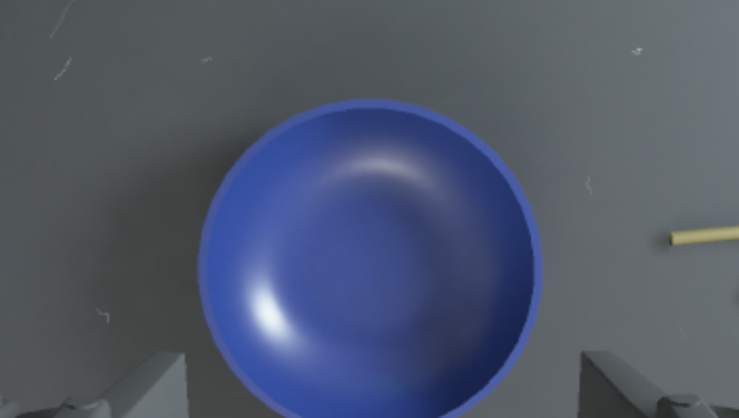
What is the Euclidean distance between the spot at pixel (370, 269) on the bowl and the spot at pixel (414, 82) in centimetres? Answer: It comes to 7.3 centimeters.
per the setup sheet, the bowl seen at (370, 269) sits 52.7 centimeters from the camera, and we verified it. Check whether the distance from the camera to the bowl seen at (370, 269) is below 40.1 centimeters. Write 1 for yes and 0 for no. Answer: 0
